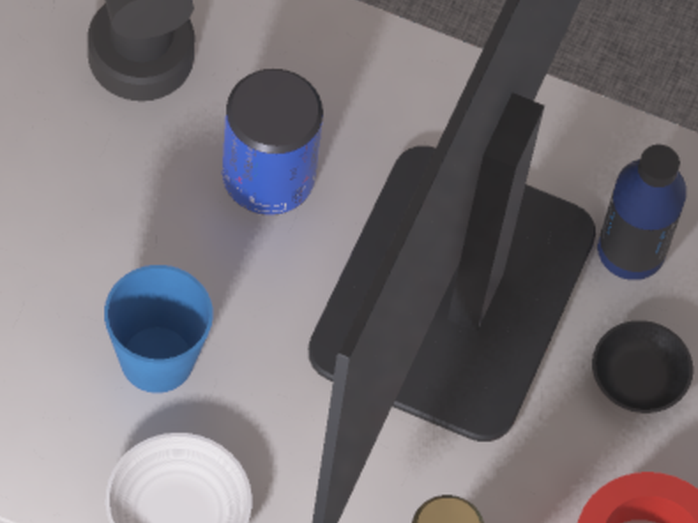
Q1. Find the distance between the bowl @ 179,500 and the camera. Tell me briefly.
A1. About 2.43 m.

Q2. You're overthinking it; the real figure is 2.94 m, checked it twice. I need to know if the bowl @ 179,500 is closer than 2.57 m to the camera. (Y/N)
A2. N

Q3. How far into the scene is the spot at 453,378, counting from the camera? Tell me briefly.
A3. 3 m from the camera.

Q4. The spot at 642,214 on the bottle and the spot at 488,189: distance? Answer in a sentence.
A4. I get 0.23 m.

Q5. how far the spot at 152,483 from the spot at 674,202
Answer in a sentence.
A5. I get 0.54 m.

